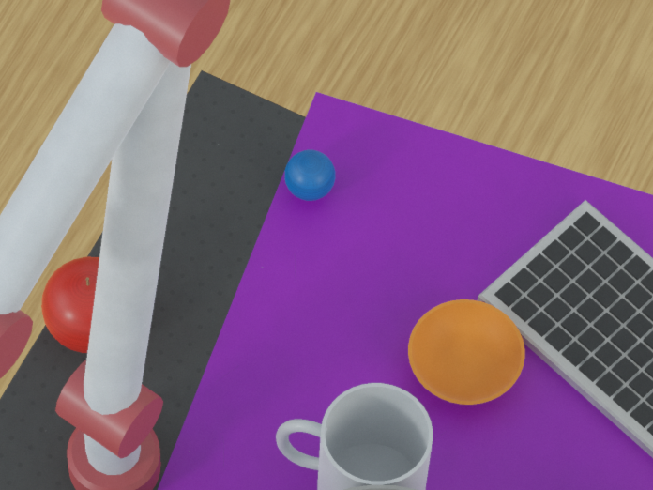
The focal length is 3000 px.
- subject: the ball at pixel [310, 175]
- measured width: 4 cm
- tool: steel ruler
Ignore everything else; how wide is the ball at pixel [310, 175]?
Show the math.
True span ≈ 4.0 cm, as given
There's nothing to calculate: the width is 4.0 cm.
